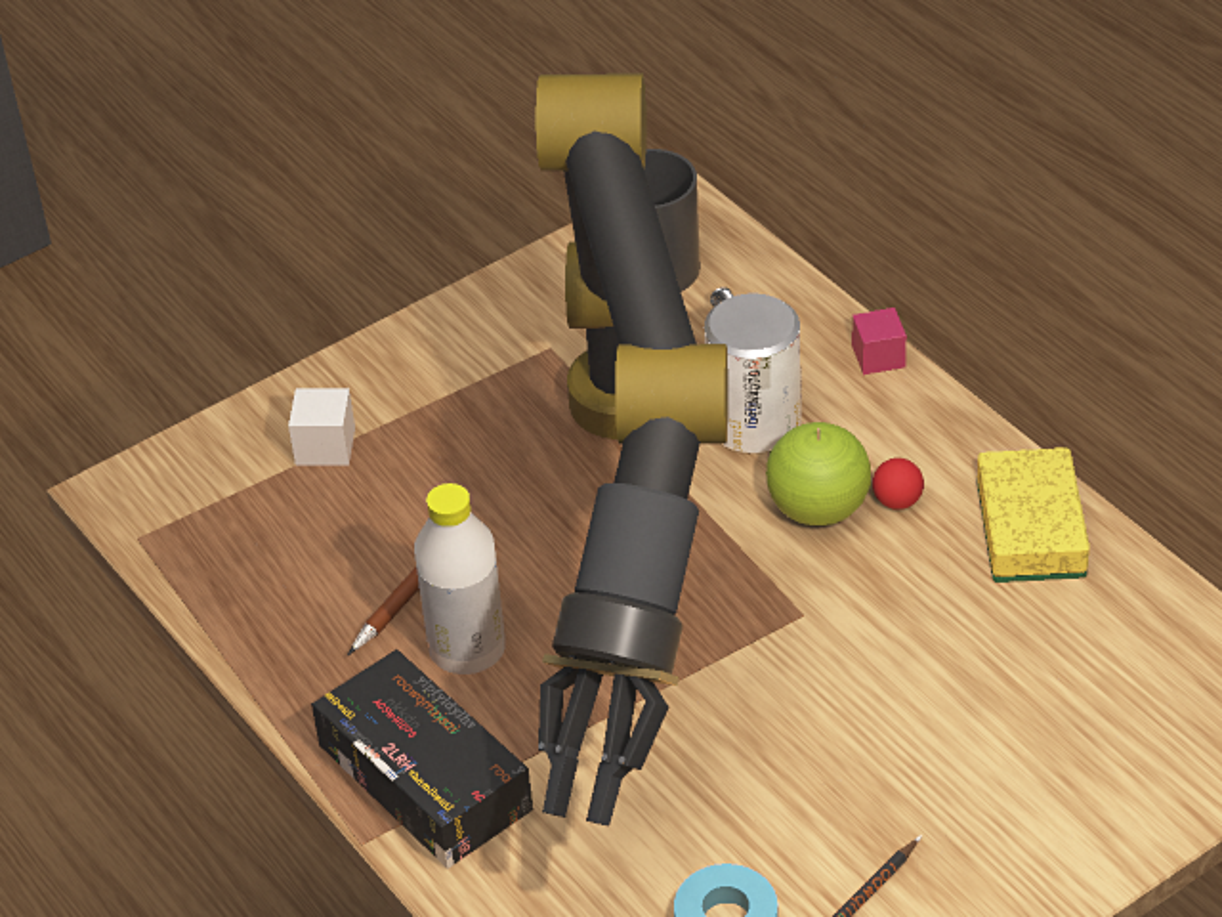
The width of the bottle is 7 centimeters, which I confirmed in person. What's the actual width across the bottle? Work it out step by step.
Physical span = 7.0 cm (given)
Answer: 7.0 cm
